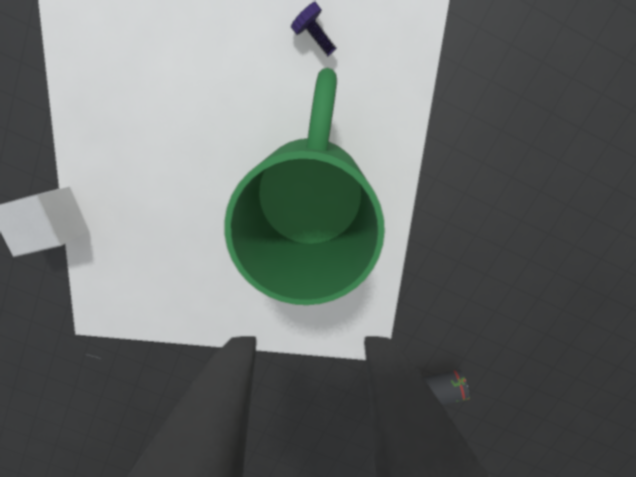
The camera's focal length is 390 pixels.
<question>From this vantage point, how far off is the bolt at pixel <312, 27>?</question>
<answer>0.217m</answer>
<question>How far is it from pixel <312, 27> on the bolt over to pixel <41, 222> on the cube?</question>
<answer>0.195m</answer>
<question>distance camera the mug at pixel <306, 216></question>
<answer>0.259m</answer>
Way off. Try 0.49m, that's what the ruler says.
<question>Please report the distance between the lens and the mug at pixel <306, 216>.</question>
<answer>0.49m</answer>
